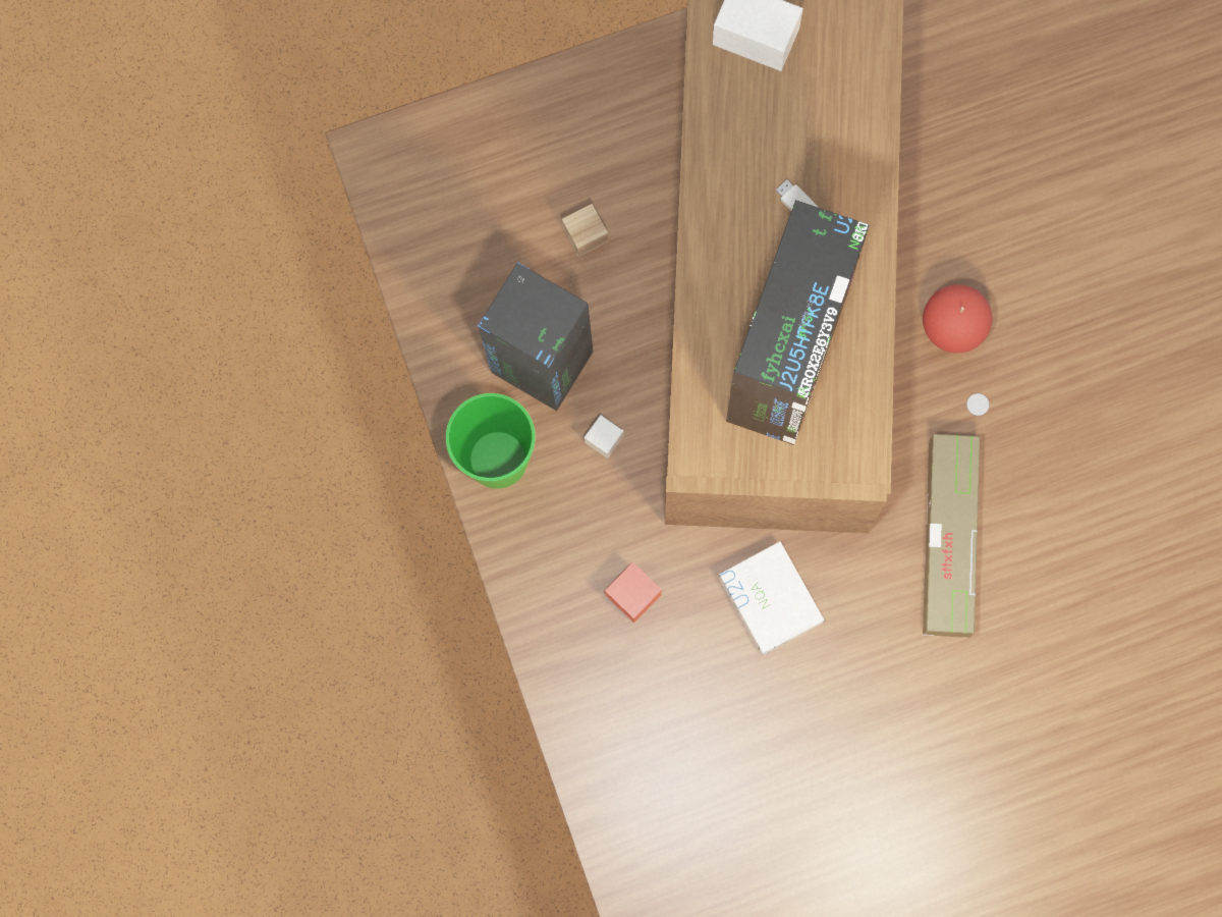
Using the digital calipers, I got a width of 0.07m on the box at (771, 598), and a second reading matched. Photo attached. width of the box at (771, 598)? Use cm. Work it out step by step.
Physical size ≈ 7.0 cm (from the question)
There's nothing to calculate: the width is 7.0 cm.
